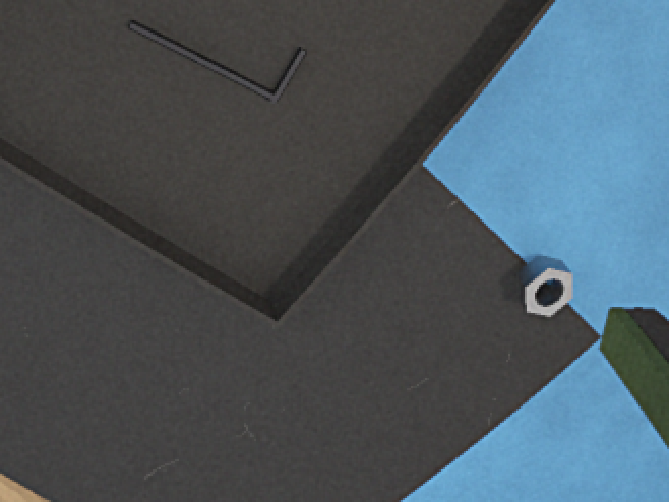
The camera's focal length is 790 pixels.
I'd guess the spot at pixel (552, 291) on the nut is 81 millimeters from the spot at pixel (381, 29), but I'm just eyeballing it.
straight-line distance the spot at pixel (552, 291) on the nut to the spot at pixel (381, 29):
166 millimeters.
